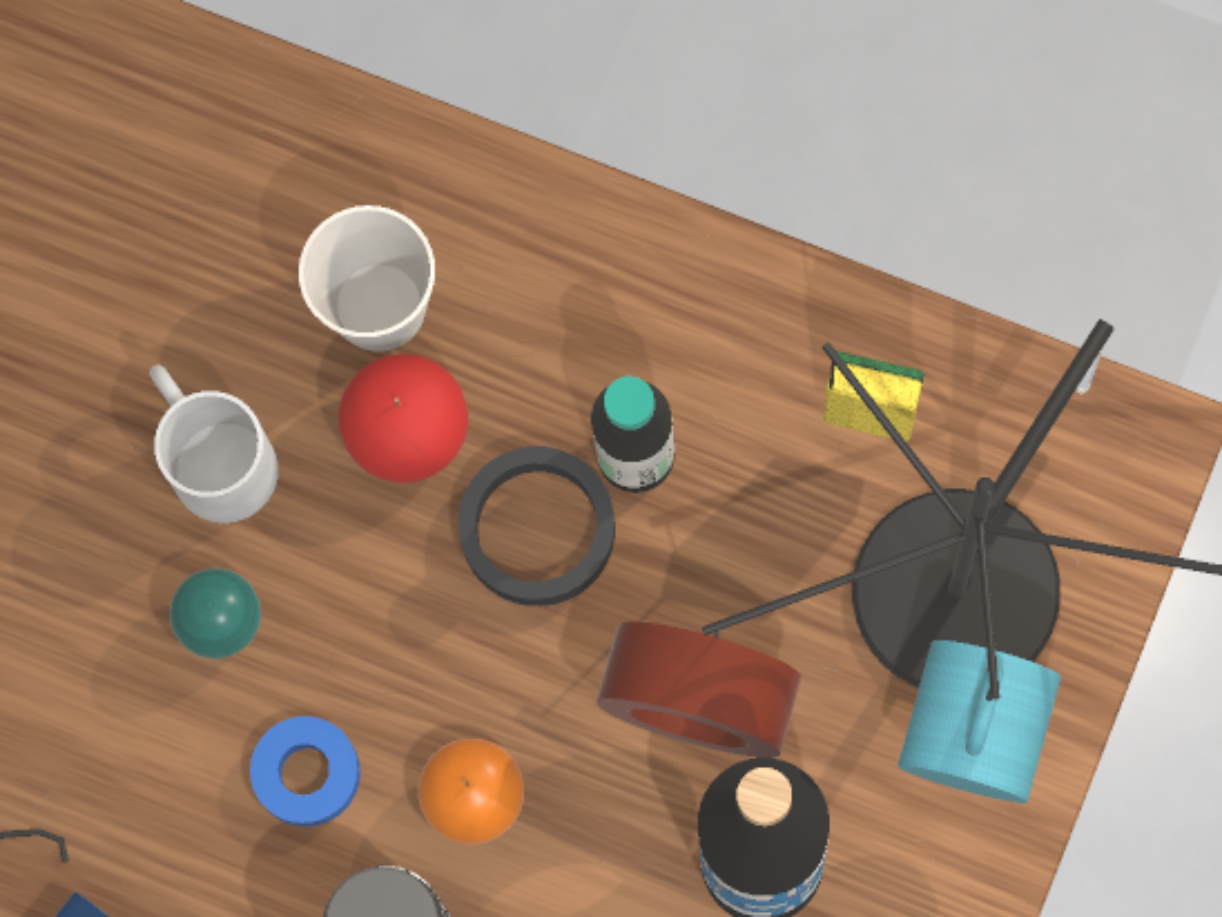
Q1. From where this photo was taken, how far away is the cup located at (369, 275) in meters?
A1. 2.43 meters

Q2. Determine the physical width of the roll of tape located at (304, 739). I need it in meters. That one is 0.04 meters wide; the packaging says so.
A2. 0.04 meters

